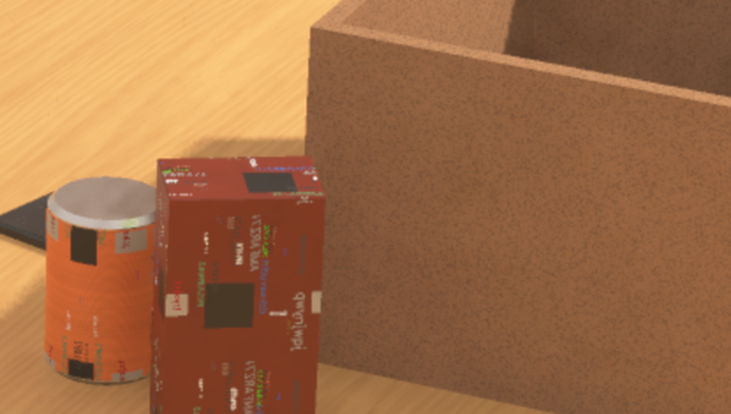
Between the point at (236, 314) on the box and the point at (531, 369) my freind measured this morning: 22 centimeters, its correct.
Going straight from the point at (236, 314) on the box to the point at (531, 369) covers 22 centimeters.
